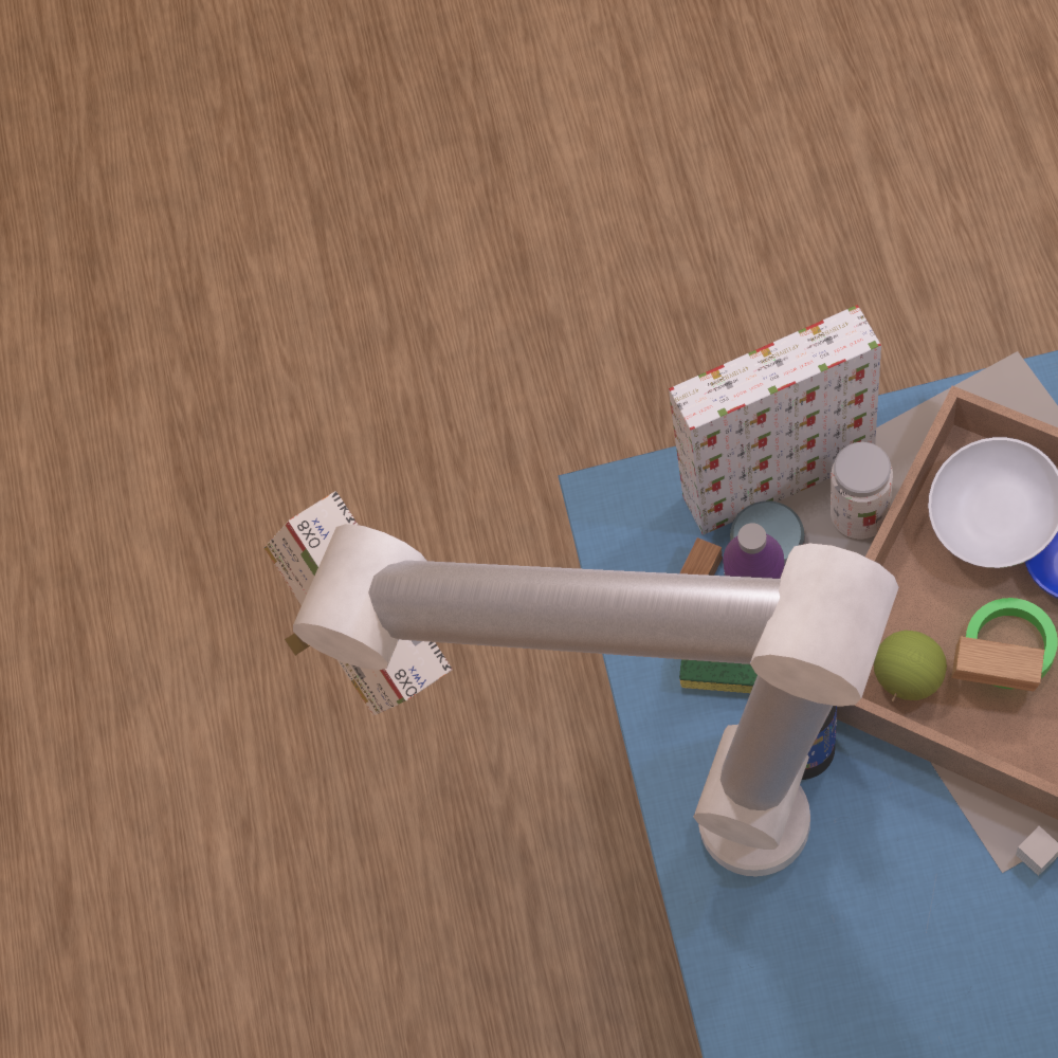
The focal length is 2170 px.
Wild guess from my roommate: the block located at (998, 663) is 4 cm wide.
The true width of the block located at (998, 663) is 5 cm.
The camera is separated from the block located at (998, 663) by 235 cm.
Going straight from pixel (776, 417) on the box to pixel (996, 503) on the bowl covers 30 cm.
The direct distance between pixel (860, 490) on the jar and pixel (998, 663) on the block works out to 24 cm.
